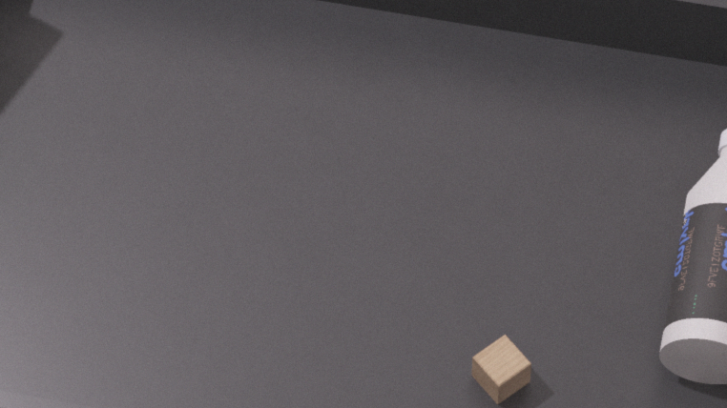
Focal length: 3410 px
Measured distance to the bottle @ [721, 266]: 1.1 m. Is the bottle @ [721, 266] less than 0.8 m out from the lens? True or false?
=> false
